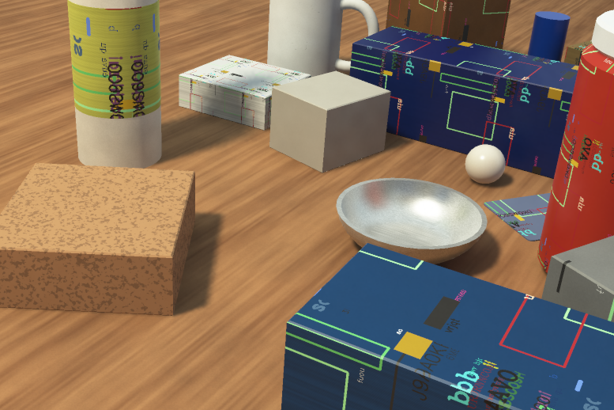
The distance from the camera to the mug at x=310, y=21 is 69.6 cm.
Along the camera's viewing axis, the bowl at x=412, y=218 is 51.7 cm out.
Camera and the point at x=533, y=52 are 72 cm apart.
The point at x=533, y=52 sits 72 cm from the camera.
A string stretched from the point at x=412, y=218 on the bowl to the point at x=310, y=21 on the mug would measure 25.3 cm.
